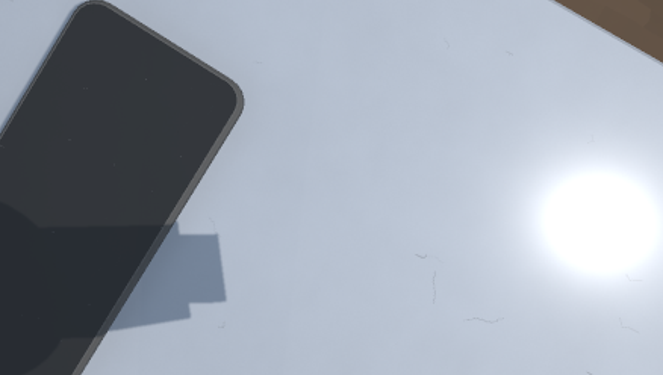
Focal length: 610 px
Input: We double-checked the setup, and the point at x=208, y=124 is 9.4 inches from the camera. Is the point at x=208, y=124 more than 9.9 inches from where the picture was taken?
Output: no
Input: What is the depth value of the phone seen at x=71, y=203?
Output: 9.5 inches
